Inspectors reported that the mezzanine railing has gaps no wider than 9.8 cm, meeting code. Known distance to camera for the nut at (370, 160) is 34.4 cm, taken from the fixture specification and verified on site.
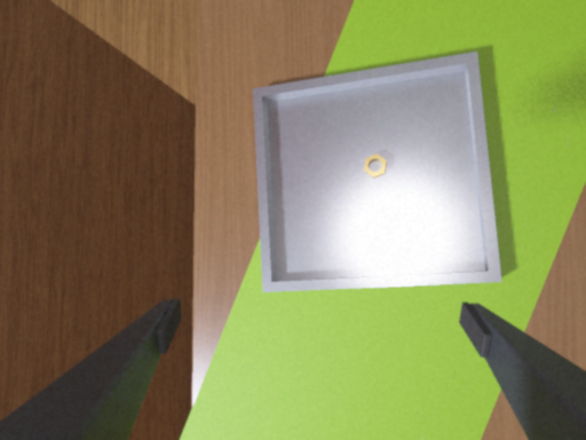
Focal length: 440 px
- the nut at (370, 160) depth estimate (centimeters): 34.4
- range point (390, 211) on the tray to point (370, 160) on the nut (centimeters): 4.2
